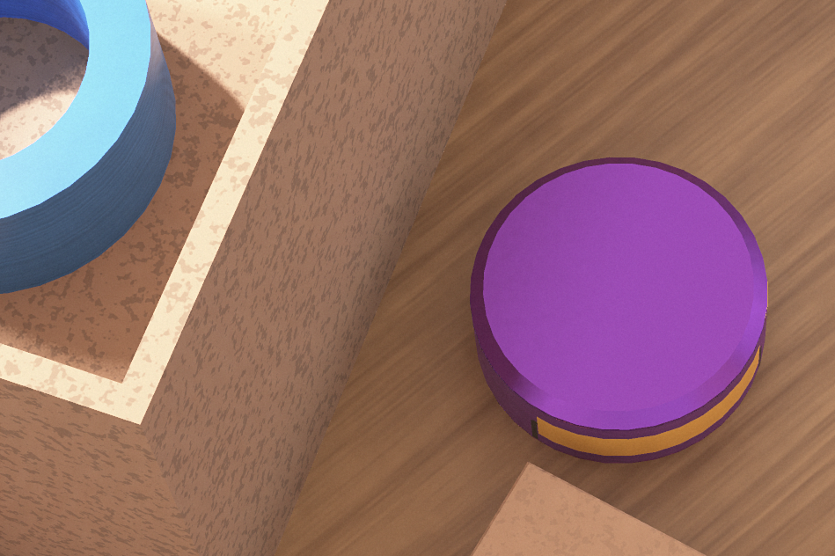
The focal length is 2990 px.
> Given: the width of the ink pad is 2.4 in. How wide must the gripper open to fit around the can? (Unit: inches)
3.3 in.
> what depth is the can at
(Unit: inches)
33.2 in.
